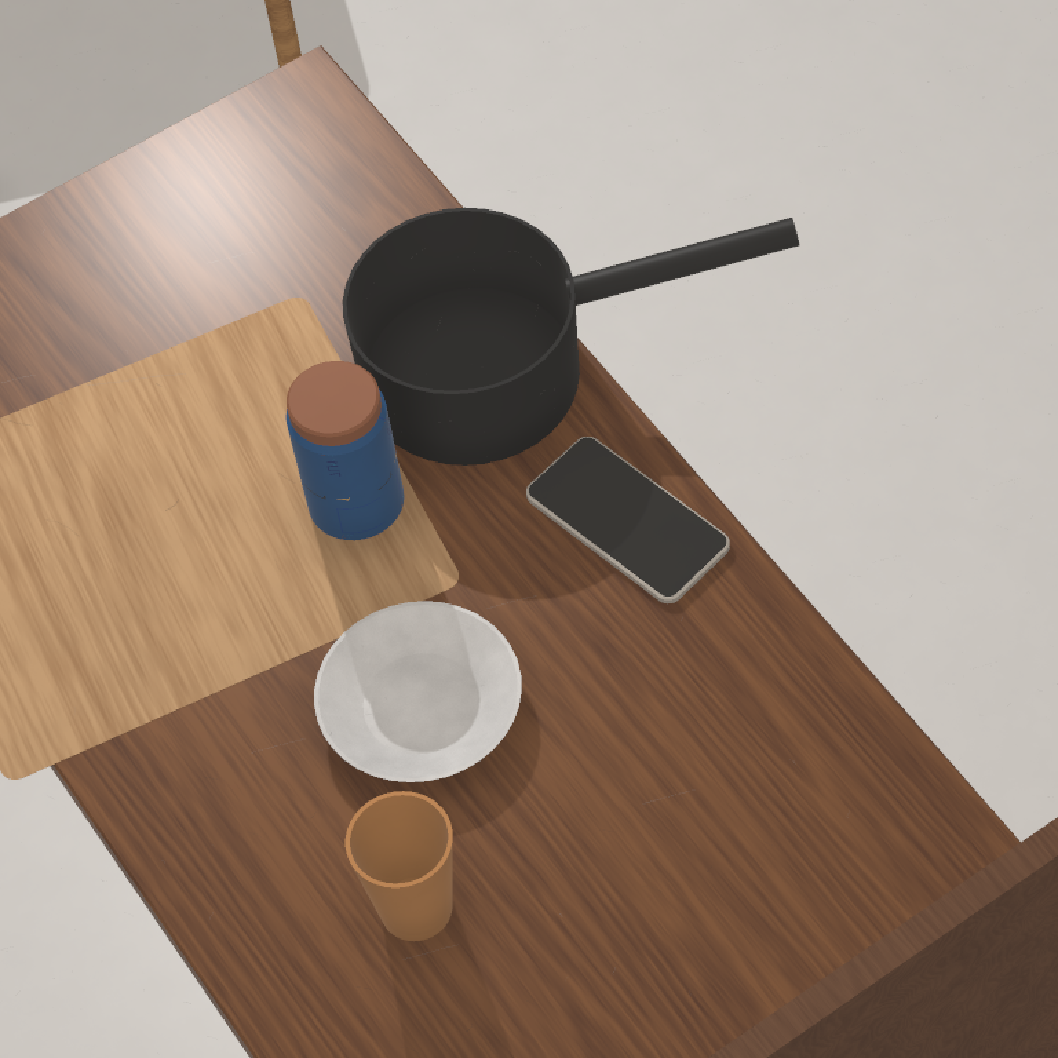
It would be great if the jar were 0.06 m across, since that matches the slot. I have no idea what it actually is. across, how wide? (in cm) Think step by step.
Depth ≈ 209.3 cm
Endpoints: (296, 462), (392, 438)
Apparent size = √((392 - 296)² + (462 - 438)²) = 99 px
Focal length ≈ 2970 px
True size = depth · apparent size / focal length = 209.3 · 99 / 2970 = 7.0 cm
